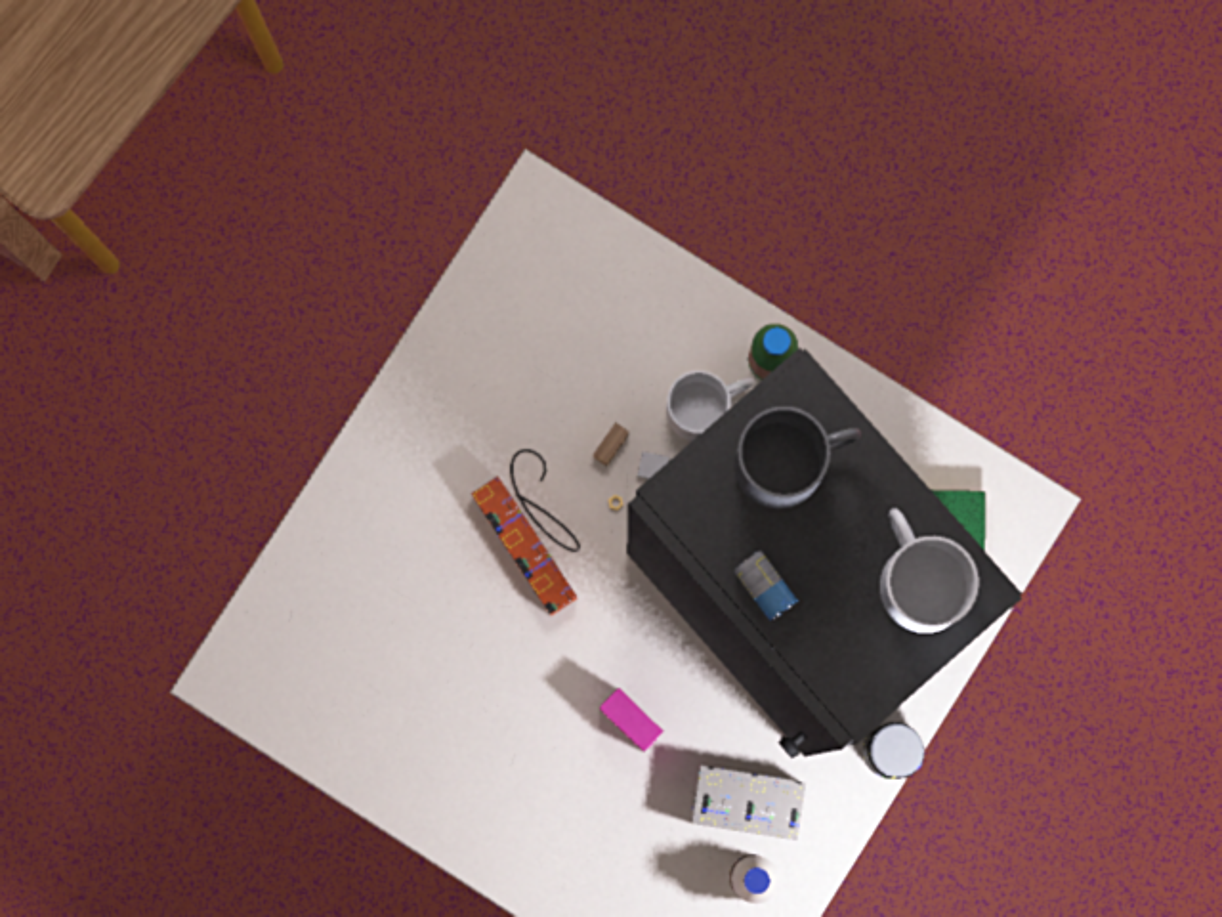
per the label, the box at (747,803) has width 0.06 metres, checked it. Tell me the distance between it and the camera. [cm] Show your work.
Actual span ≈ 6.0 cm (given)
Opposite edges: (743, 832), (753, 773)
Span in the image = √((753 - 743)² + (832 - 773)²) = 60 px
Focal length ≈ 2960 px
Depth = focal length × actual span / span in the image = 2960 × 6.0 / 60 = 296.0 cm
